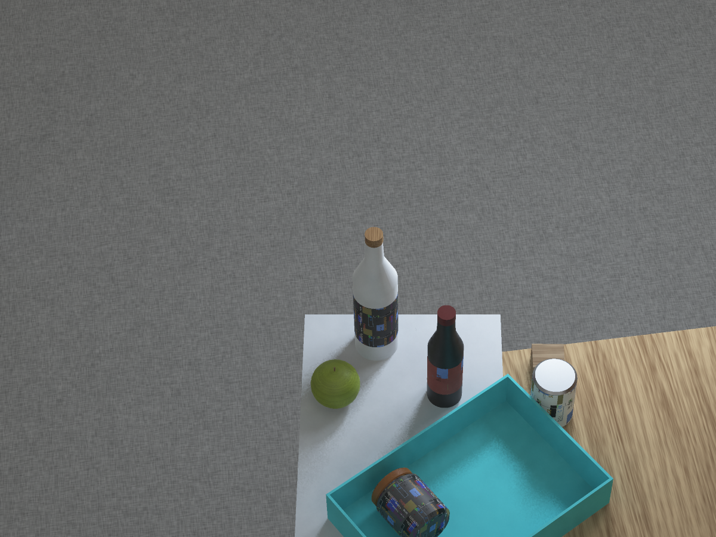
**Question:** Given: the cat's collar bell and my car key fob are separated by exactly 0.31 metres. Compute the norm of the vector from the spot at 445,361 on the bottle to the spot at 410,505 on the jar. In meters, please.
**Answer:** 0.26 metres

